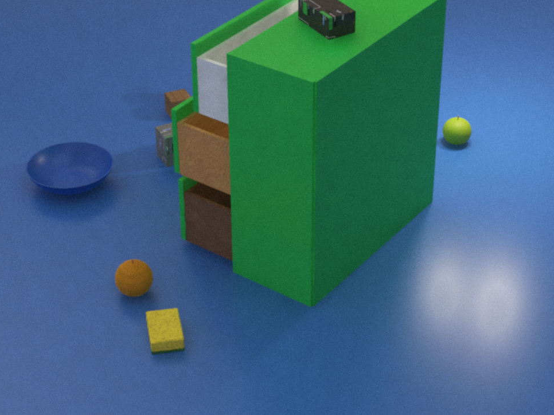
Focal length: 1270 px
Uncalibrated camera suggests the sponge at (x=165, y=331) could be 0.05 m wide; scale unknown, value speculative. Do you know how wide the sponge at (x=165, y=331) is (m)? Approximately 0.06 m.
